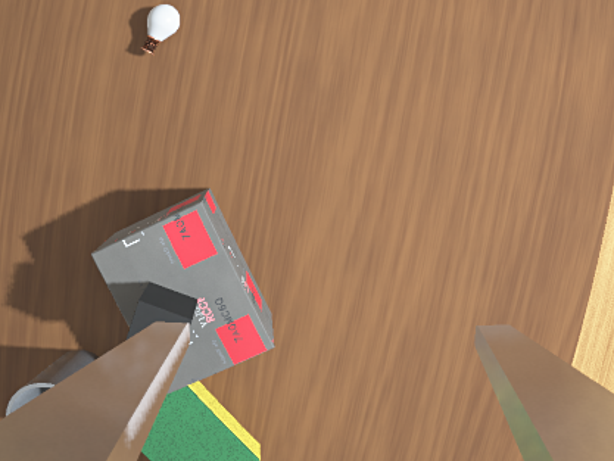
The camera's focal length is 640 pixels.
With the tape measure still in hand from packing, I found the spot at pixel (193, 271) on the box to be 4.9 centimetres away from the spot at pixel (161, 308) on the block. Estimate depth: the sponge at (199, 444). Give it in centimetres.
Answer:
49.6
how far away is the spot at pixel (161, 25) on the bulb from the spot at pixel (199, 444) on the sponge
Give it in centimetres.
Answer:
33
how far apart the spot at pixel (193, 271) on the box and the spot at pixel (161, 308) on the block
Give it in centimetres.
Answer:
4.9
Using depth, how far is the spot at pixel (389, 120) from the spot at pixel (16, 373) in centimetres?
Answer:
38.4
